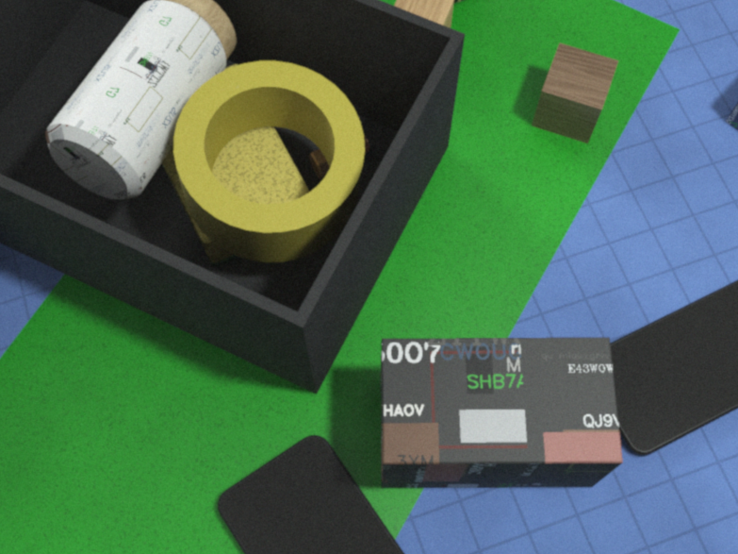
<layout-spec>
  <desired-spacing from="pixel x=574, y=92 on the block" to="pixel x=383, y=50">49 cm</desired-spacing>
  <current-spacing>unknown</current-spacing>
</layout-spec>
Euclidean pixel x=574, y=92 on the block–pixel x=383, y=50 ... 13.4 cm
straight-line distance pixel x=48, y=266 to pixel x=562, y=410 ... 34.6 cm
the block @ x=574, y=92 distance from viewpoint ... 60 cm
